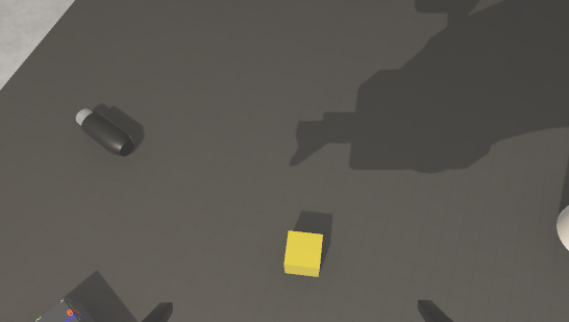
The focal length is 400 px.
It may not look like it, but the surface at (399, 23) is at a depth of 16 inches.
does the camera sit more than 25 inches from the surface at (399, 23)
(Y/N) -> N
